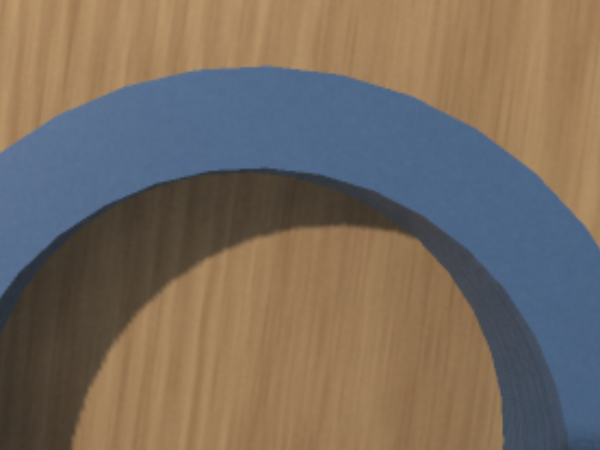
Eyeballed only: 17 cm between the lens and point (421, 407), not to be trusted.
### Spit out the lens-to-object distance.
14 cm

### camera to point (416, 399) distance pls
14 cm

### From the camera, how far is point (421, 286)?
14 cm

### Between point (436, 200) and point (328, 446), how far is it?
4.4 cm

